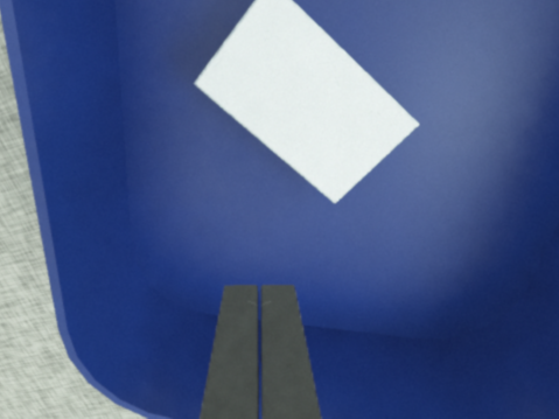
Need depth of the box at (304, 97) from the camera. Approximately 14 cm.
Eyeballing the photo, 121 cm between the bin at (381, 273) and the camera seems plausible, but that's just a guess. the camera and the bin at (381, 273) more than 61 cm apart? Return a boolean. False
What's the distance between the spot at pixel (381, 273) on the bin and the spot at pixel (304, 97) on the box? Approximately 11 cm.
